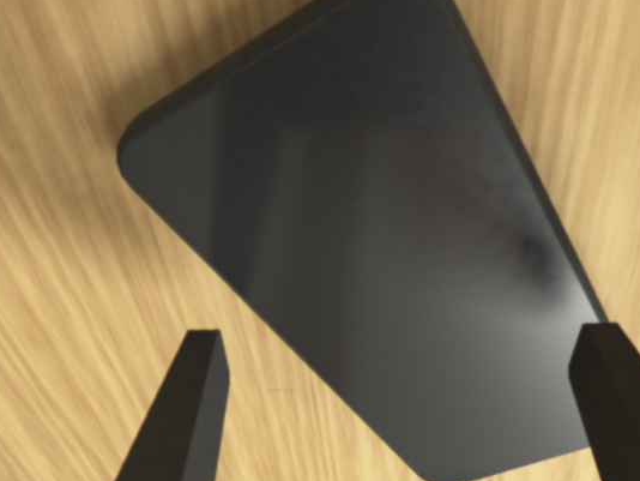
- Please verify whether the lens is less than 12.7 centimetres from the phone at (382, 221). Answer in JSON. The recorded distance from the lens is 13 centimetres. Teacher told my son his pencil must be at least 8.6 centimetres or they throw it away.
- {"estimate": false}
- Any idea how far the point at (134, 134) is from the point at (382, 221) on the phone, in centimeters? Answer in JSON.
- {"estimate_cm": 5.3}
